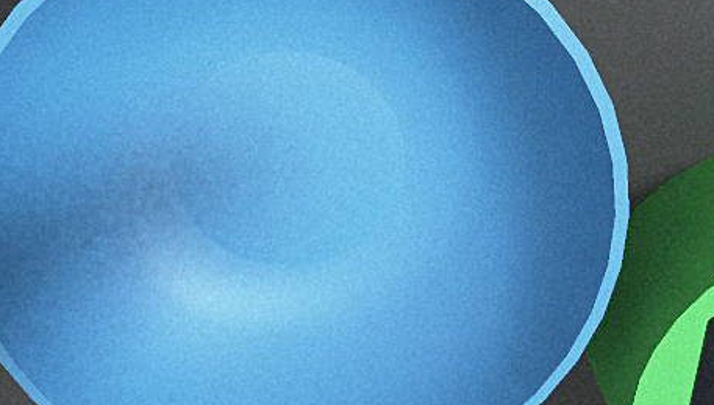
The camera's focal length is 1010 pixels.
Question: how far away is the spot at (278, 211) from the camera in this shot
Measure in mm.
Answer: Somewhere near 275 mm.

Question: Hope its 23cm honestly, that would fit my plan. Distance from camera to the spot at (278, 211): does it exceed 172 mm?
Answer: yes

